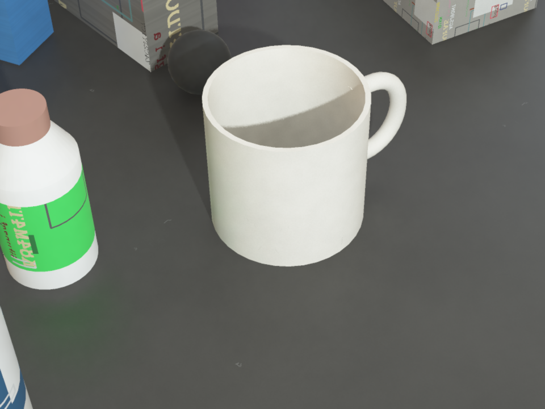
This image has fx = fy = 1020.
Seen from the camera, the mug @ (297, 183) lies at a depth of 54 centimeters.
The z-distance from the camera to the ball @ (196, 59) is 66 centimeters.
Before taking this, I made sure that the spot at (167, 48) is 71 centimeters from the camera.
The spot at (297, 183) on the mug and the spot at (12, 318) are 17 centimeters apart.
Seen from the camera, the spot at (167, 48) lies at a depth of 71 centimeters.
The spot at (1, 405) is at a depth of 45 centimeters.
